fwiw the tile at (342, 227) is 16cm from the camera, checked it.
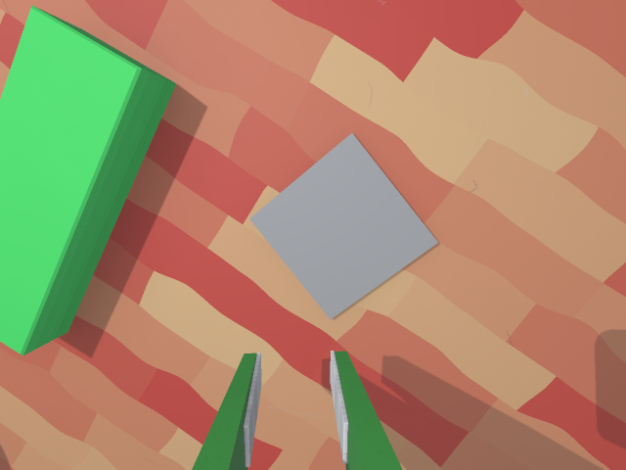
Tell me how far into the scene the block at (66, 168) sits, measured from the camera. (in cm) 14.8cm.
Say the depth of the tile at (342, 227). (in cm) It's 16cm away.
